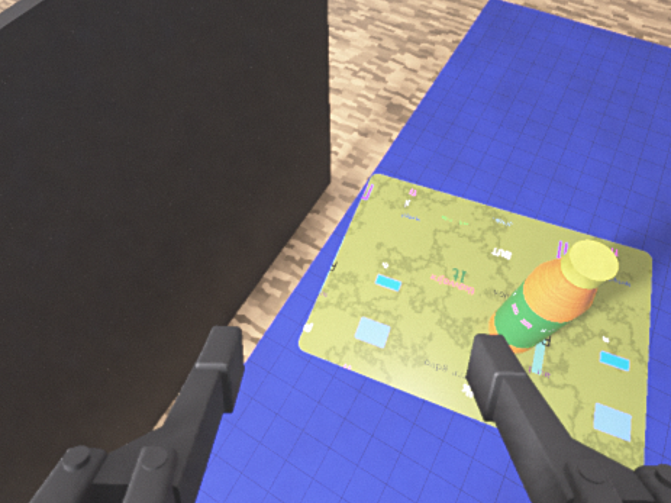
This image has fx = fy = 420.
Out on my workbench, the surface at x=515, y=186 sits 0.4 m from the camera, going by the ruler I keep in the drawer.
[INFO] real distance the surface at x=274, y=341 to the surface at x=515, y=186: 0.27 m
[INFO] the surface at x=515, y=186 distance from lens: 0.4 m
